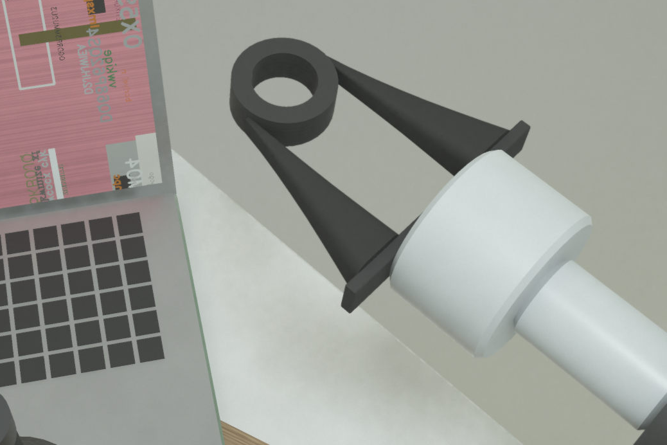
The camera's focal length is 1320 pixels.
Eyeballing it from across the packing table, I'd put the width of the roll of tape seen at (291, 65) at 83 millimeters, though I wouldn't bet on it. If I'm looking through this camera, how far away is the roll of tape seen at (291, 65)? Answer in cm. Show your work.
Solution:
True size ~ 5.0 cm
Endpoints: (230, 81), (335, 100)
Size in pixels = sqrt((335 - 230)**2 + (100 - 81)**2) = 107 px
Depth = focal length * true size / size in pixels = 1320 * 5.0 / 107 = 61.7 cm
